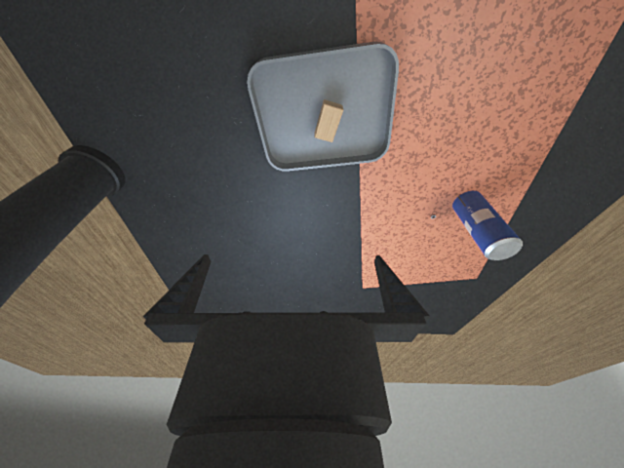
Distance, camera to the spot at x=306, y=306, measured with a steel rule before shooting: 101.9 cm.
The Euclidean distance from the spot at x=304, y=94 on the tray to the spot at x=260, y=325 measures 44 cm.
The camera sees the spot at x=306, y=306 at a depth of 101.9 cm.
